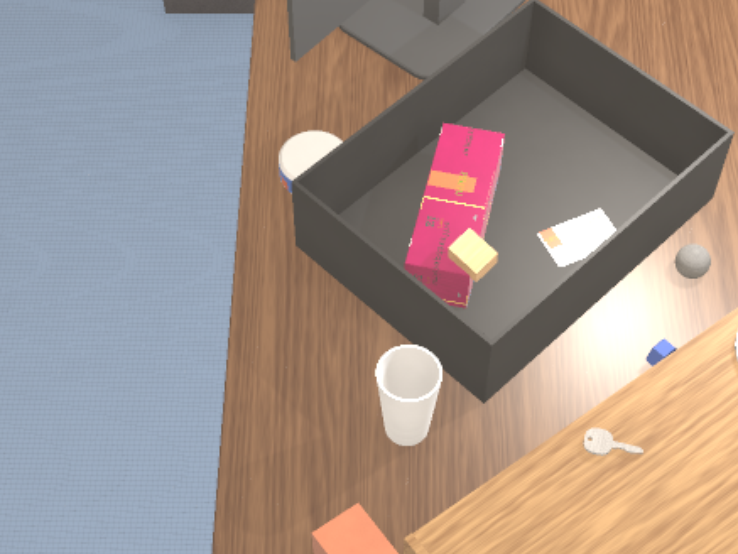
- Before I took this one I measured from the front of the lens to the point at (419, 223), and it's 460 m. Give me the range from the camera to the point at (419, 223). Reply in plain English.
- That 460 m doesn't fit this picture. I'd estimate 1.63 m.
